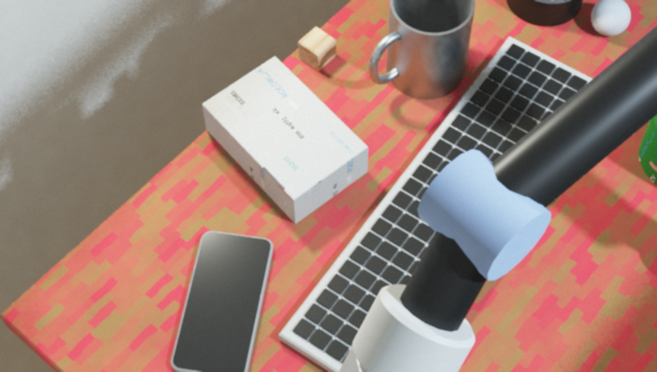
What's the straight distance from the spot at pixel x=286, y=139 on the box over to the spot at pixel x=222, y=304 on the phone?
The distance is about 179 millimeters.
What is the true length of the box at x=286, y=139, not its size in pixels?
It measures roughly 158 millimeters.
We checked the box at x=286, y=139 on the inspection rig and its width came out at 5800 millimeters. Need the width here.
Roughly 105 millimeters. The 5800 millimeters figure must have the wrong number or unit.
